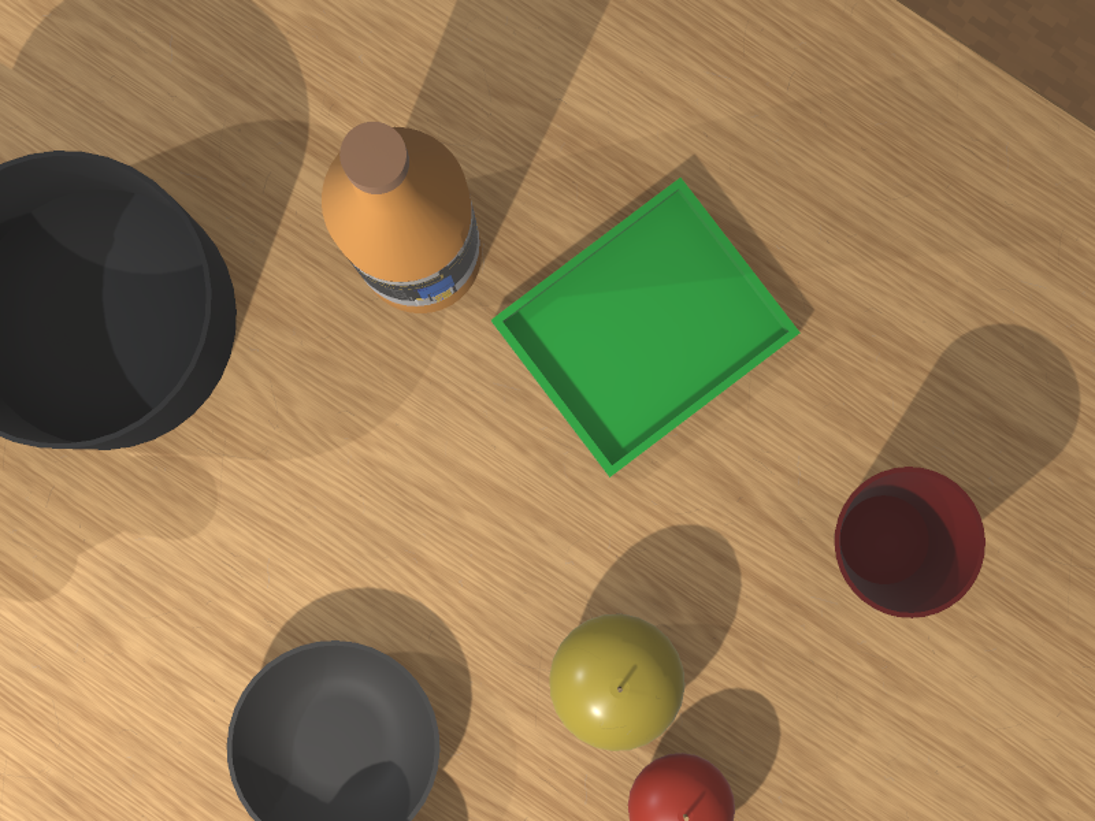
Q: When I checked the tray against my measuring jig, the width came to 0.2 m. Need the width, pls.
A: It's 0.2 m, as stated.
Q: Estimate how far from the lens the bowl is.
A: The camera is 1.461 m from the bowl.
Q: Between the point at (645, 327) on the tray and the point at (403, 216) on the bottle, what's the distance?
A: 0.365 m
